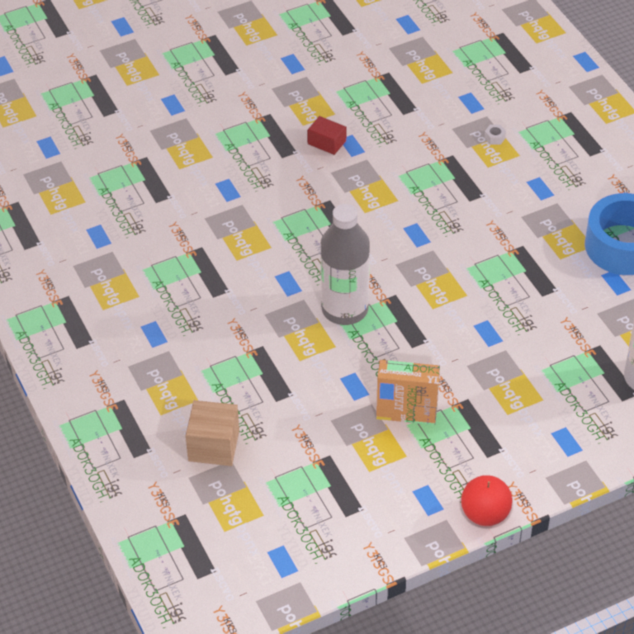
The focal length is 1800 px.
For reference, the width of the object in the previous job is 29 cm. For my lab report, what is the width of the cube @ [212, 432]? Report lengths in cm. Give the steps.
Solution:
Depth ≈ 214.5 cm
Endpoints: (187, 430), (238, 435)
Apparent size = √((238 − 187)² + (435 − 430)²) = 51 px
True size = depth × apparent size / focal length = 214.5 × 51 / 1800 = 6.1 cm
